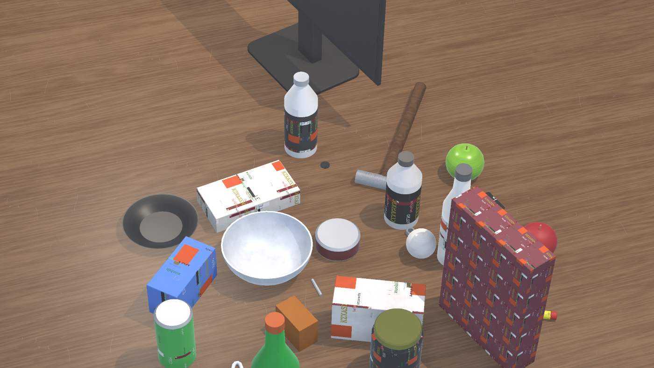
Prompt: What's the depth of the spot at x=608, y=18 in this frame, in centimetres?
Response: 307 cm

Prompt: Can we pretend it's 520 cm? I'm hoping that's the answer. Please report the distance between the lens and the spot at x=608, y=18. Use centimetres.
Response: 307 cm

